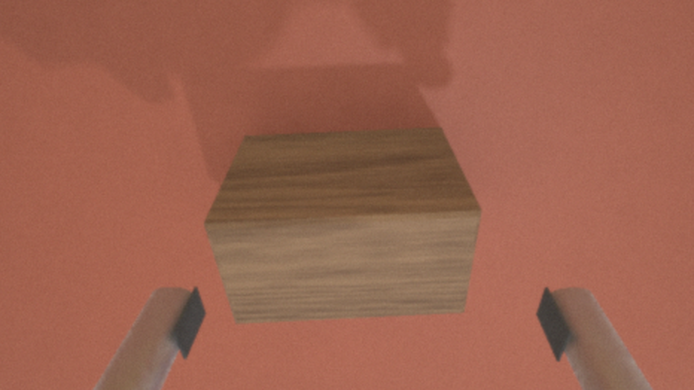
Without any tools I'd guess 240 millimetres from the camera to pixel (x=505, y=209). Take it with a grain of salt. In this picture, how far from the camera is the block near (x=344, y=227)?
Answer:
114 millimetres
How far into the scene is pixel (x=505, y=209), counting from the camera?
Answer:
185 millimetres
